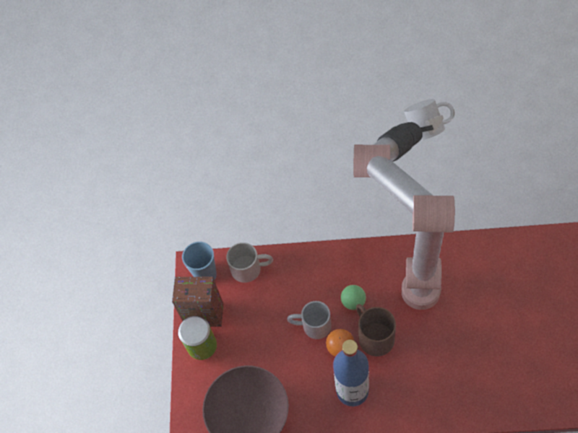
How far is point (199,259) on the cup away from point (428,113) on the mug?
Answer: 0.7 metres
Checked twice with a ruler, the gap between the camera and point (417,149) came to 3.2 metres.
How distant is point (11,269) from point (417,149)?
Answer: 1.6 metres
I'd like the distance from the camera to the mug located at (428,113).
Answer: 1.9 metres
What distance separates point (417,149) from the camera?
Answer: 3.2 metres
